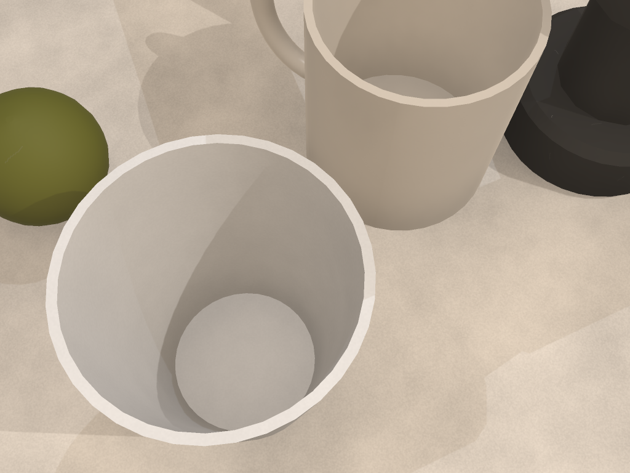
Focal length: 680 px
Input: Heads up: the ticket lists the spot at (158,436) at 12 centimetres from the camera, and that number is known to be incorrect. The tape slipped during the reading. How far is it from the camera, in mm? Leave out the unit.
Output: 167
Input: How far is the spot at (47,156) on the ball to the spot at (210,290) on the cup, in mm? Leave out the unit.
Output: 81
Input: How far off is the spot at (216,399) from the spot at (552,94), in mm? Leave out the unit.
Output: 187
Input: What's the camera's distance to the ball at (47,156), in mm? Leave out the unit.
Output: 257
